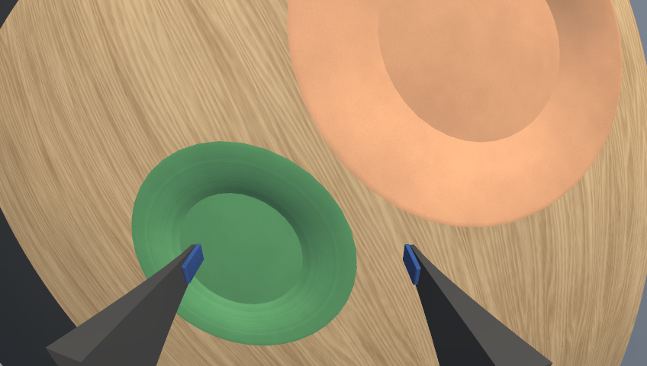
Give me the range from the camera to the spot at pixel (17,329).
roughly 126 cm
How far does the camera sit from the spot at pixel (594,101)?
roughly 13.5 cm
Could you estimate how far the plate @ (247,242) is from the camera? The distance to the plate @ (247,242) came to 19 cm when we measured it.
19 cm
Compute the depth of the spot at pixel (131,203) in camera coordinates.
roughly 19 cm
